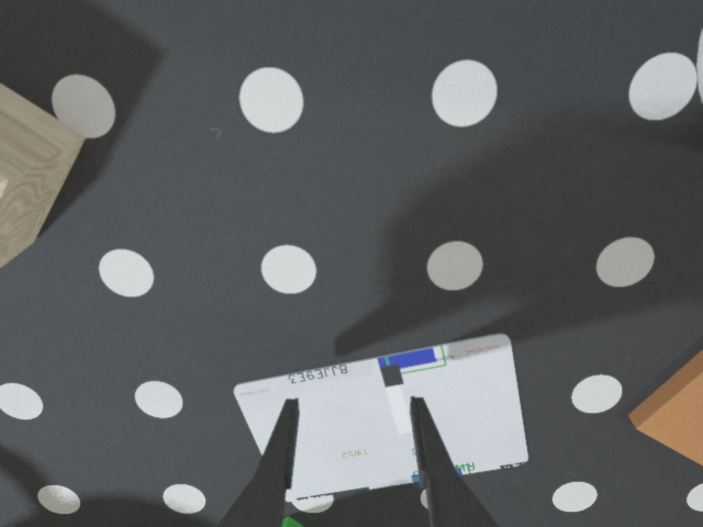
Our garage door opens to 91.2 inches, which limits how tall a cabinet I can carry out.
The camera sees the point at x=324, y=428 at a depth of 7 inches.
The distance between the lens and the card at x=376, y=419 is 6.9 inches.
